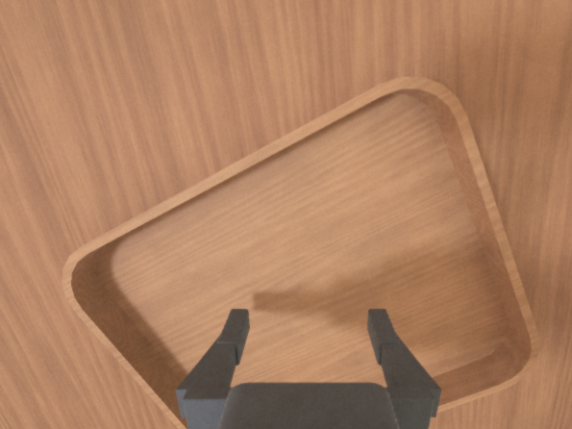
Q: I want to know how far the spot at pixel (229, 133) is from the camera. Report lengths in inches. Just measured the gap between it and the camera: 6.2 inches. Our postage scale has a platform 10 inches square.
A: 6.2 inches.
